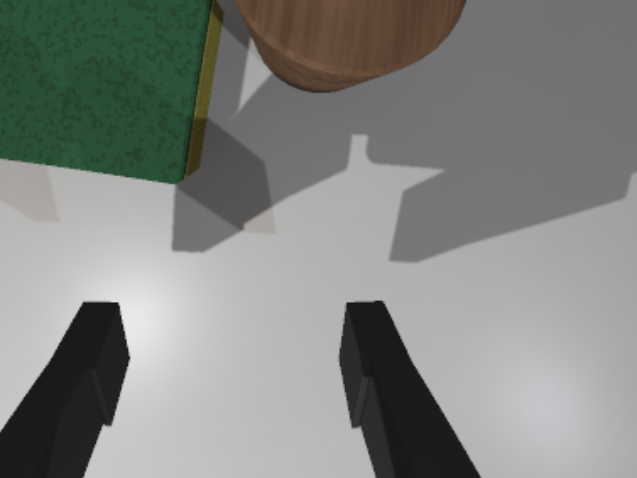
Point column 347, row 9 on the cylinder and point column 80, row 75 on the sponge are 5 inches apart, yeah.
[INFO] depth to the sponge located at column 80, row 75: 7.1 inches
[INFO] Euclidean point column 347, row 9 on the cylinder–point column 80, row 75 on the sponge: 5 inches
